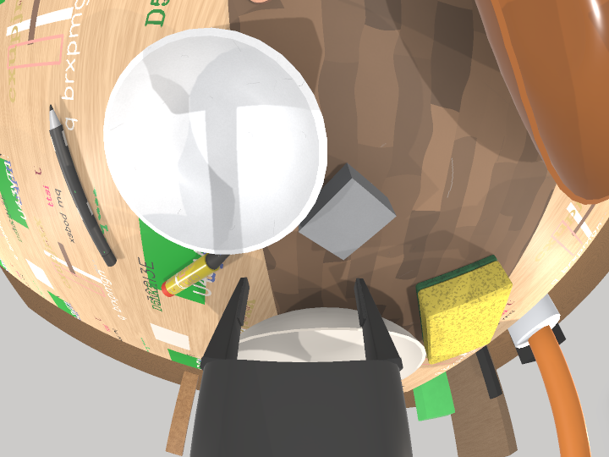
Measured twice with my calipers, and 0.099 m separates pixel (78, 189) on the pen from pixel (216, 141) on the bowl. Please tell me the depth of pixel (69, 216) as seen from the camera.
0.12 m.
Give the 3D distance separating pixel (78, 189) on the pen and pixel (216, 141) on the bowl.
0.099 m.
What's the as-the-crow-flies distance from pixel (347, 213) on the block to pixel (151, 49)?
0.092 m.
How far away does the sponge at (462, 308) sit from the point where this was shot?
0.118 m.
